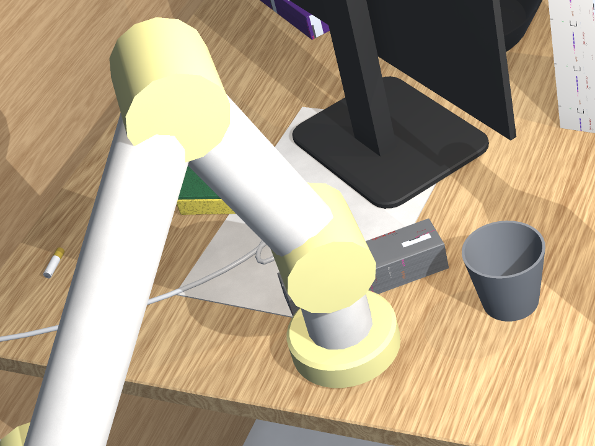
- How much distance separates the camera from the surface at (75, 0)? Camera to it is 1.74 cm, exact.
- It looks closer to 1.74 m, so I'd double-check that 1.74 cm.
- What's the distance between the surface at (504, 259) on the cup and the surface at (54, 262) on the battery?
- 0.55 m
